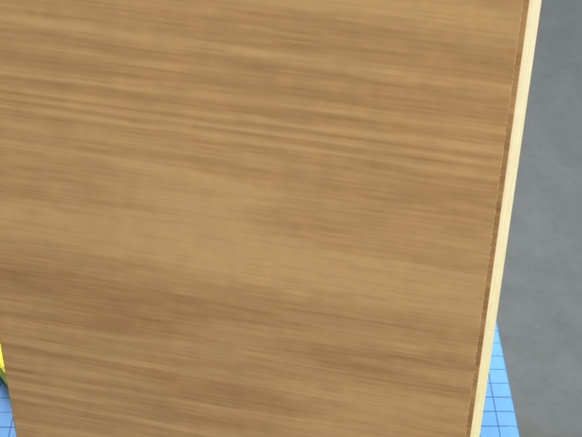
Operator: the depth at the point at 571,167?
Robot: 265 centimeters.
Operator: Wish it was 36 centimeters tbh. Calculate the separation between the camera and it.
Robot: 265 centimeters.
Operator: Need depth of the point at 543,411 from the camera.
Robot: 211 centimeters.
